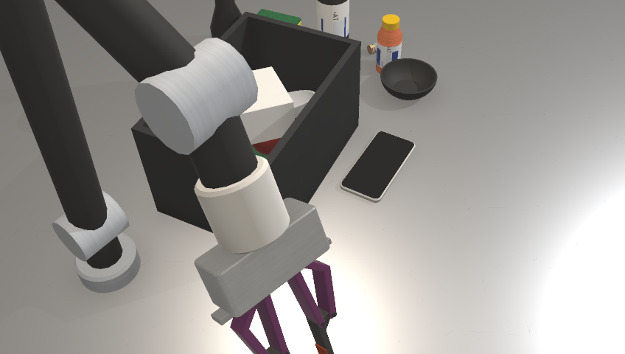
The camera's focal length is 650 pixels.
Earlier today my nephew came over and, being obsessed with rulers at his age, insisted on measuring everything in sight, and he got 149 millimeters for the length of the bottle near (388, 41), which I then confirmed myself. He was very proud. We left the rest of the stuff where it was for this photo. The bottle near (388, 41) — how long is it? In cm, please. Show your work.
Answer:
Actual size = 14.9 cm (given)
No estimate is needed, so the answer is 14.9 cm.
